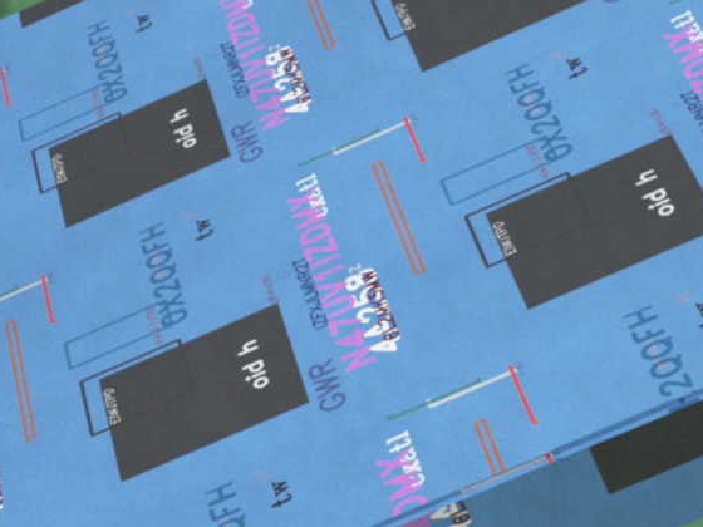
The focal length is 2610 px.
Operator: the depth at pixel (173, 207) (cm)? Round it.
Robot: about 43 centimetres
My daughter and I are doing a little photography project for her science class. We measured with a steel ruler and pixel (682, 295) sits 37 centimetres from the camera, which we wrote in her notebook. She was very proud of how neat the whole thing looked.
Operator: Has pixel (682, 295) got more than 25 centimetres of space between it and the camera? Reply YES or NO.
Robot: YES
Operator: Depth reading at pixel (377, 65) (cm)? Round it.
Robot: about 43 centimetres
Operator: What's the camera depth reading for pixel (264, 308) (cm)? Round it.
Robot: about 40 centimetres
